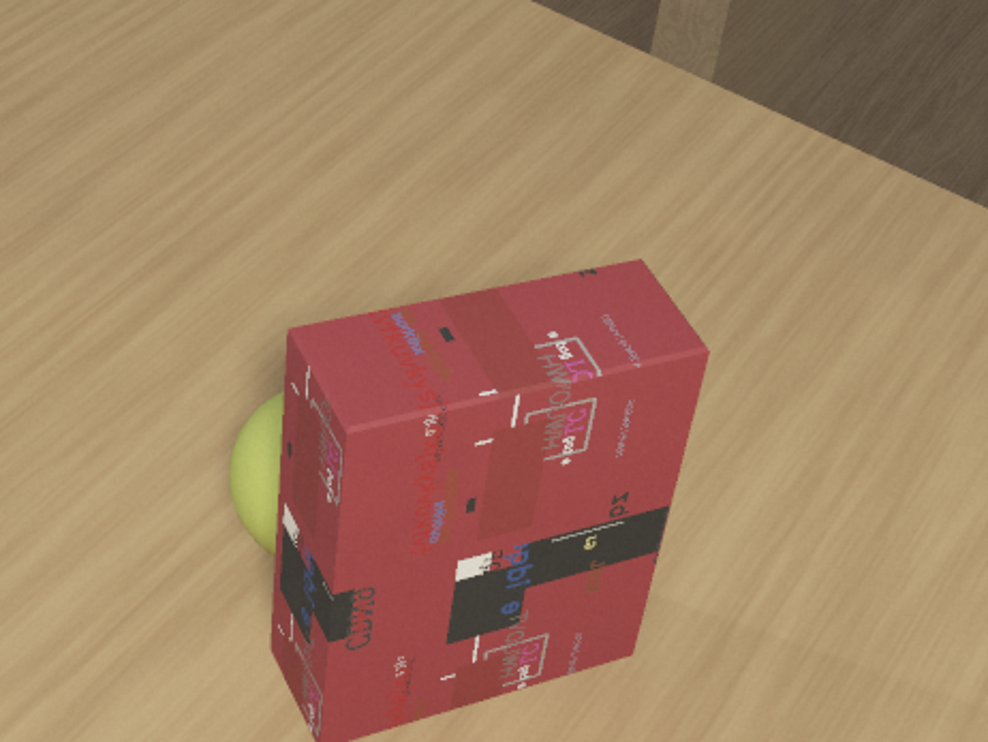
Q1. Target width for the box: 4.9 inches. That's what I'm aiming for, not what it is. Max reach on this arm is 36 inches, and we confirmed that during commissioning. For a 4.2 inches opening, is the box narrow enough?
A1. Yes.

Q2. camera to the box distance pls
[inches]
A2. 14.3 inches.

